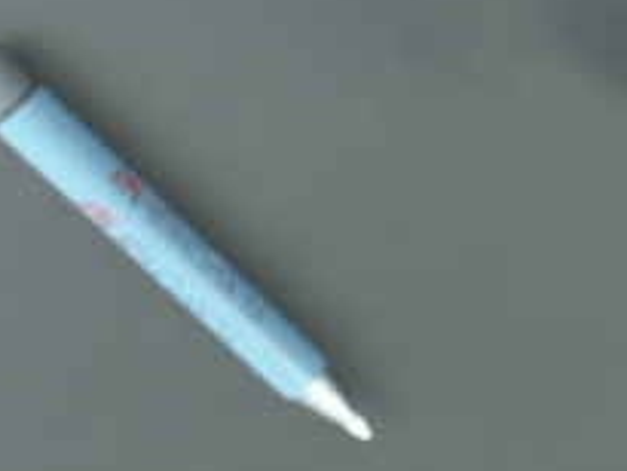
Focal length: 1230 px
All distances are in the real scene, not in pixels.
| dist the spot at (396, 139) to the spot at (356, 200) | 0.5 inches |
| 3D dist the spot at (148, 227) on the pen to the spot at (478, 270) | 2.1 inches |
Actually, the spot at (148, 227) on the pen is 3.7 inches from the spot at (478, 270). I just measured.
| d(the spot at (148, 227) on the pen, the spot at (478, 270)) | 3.7 inches |
